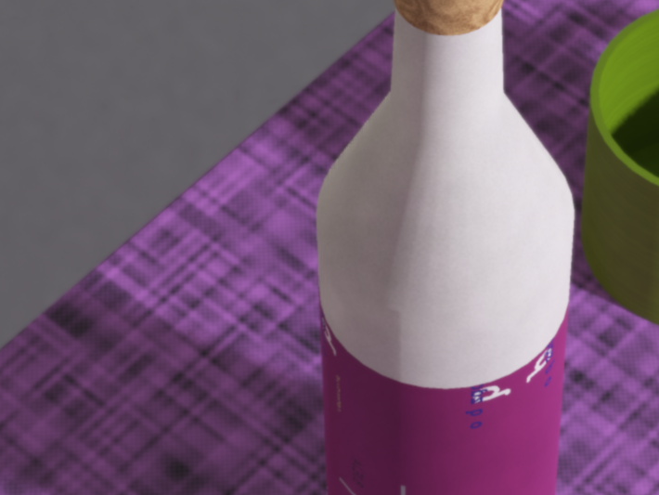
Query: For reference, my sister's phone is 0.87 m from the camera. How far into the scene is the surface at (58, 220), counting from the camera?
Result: roughly 2.248 m
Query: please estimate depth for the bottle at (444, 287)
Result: roughly 0.906 m
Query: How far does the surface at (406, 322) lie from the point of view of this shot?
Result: roughly 0.916 m
